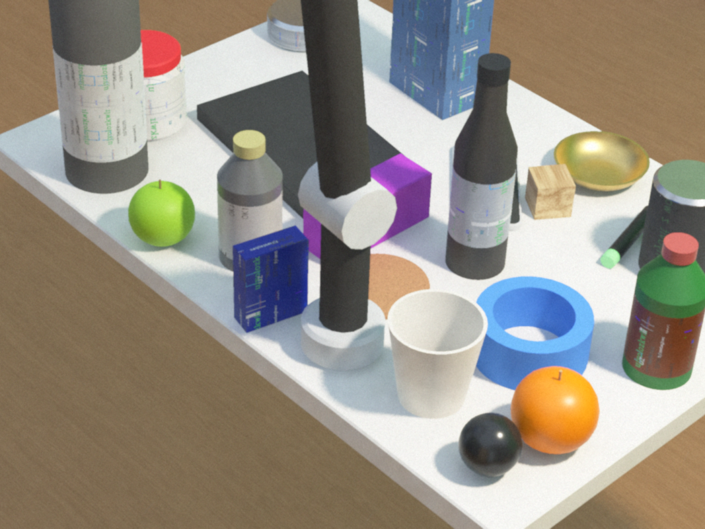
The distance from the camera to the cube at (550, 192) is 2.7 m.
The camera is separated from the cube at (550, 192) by 2.7 m.
